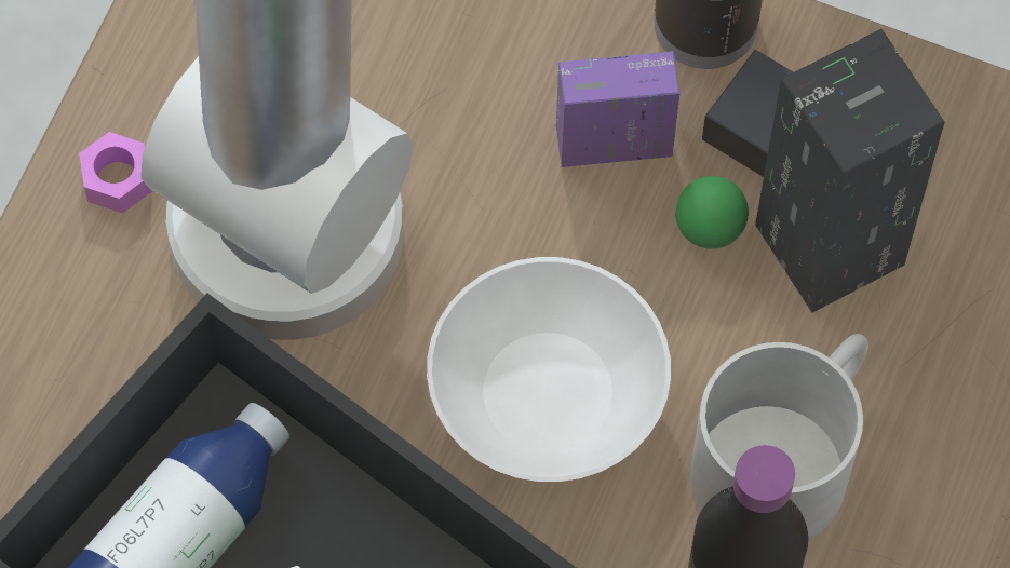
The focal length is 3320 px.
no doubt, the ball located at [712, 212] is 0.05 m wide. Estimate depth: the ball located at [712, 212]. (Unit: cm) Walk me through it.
Actual span = 5.0 cm (given)
Endpoints: (675, 212), (748, 212)
Span in pixels = 748 - 675 = 73 px
Distance from the camera = focal length · actual span / span in pixels = 3320 · 5.0 / 73 = 227.4 cm
